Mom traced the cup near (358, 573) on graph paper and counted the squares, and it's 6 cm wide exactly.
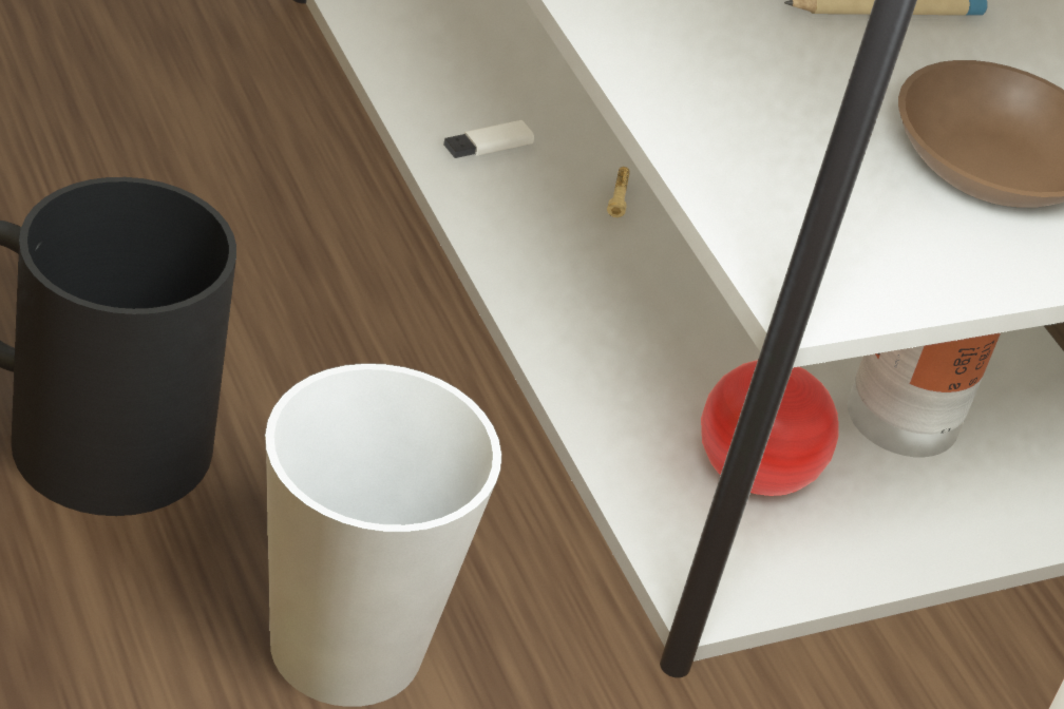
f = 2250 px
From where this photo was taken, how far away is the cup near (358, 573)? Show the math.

Real size = 6.0 cm (your figure)
Opposite edges: (268, 535), (473, 535)
Size in the image = 473 - 268 = 205 px
Depth = focal length * real size / size in the image = 2250 * 6.0 / 205 = 65.9 cm
